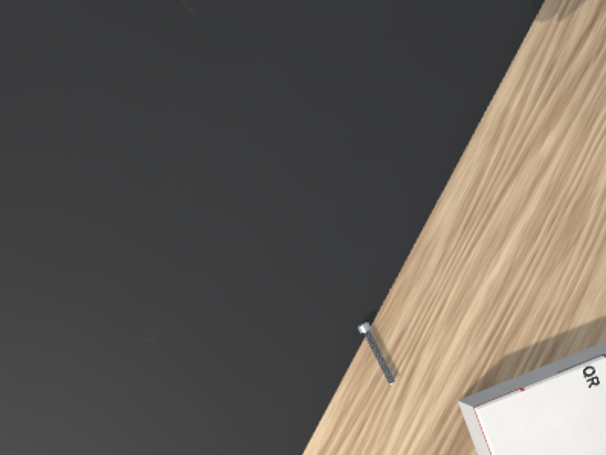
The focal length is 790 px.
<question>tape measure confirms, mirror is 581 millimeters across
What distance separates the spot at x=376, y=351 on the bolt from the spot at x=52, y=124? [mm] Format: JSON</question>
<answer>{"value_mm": 152}</answer>
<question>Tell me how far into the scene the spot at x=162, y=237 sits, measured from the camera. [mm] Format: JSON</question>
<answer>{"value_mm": 304}</answer>
